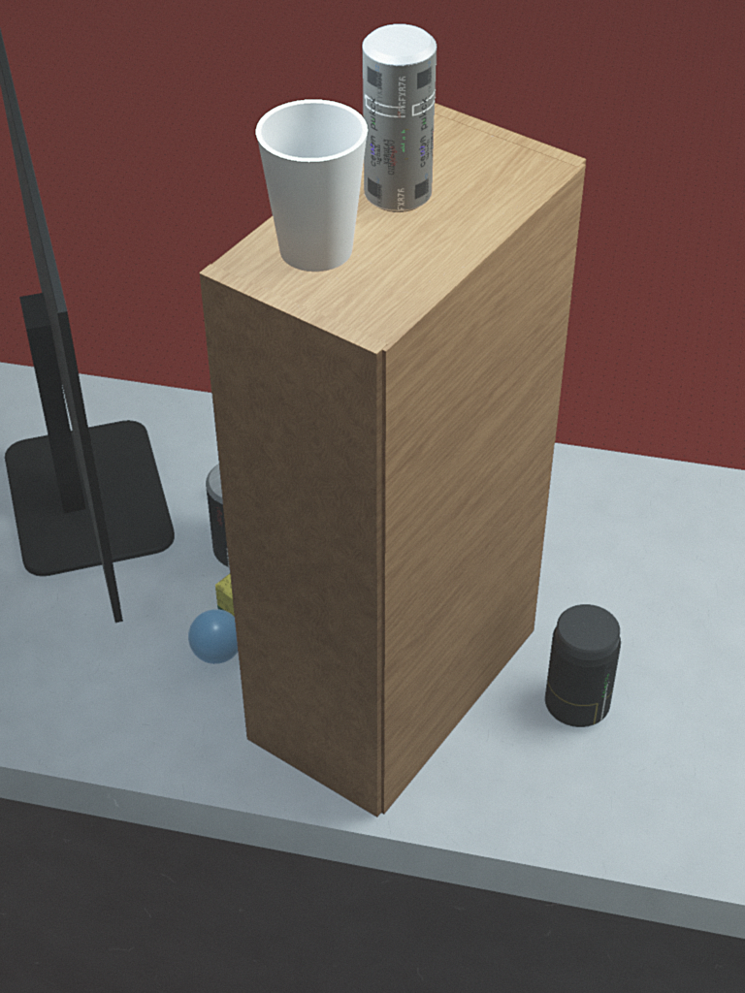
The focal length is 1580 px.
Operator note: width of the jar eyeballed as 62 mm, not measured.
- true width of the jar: 66 mm
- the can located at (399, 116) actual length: 139 mm
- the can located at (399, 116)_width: 52 mm
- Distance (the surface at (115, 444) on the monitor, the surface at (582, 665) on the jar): 656 mm
